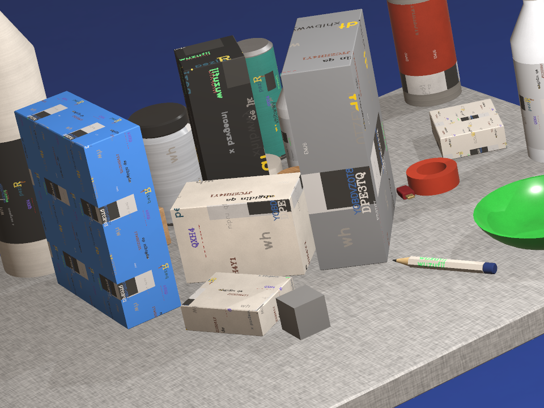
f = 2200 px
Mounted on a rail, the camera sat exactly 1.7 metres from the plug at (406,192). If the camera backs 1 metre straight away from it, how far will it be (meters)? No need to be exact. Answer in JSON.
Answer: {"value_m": 2.7}
